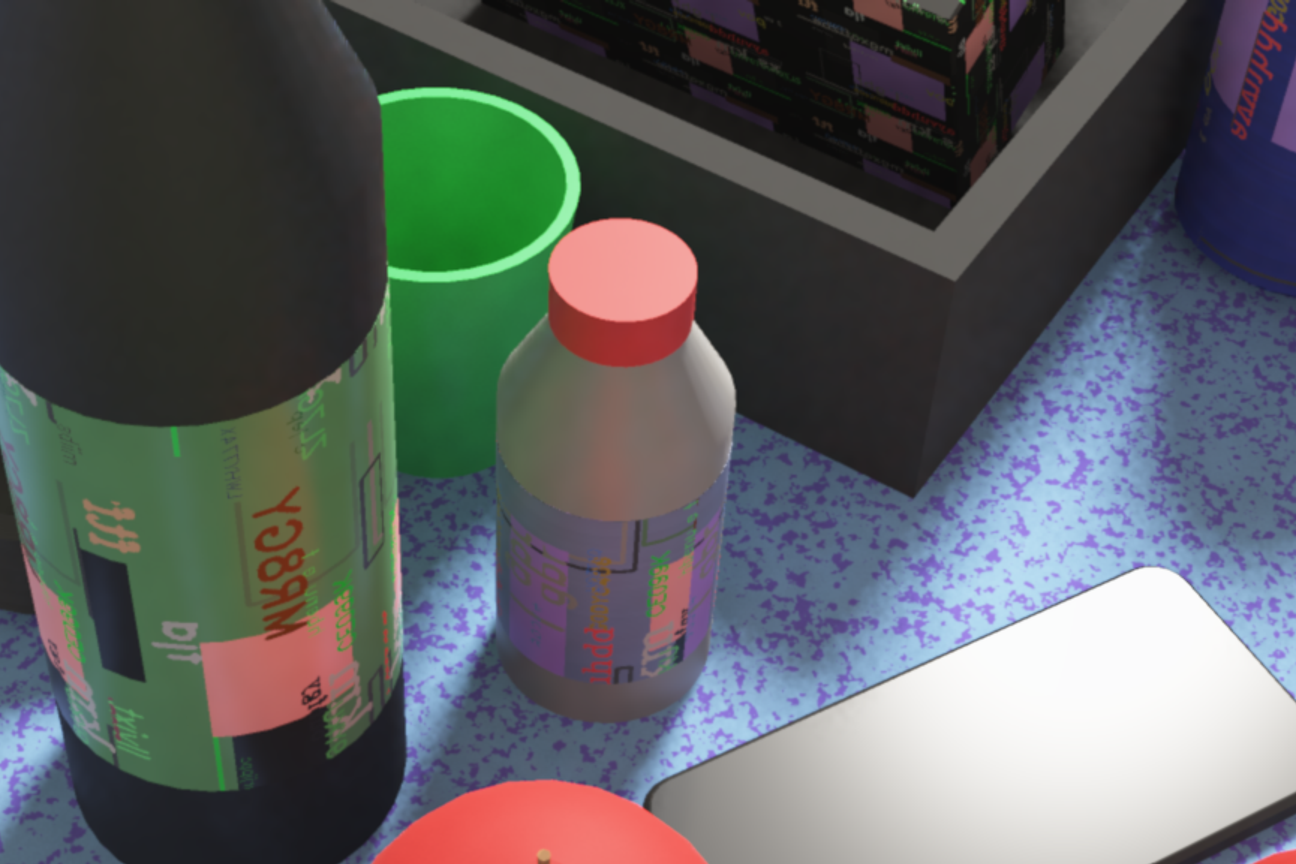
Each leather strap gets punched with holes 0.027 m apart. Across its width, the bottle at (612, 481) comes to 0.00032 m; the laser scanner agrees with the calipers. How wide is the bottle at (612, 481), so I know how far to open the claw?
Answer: About 0.05 m, going by the photo. Is 0.00032 m a typo?
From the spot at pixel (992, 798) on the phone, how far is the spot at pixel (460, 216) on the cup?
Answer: Approximately 0.197 m
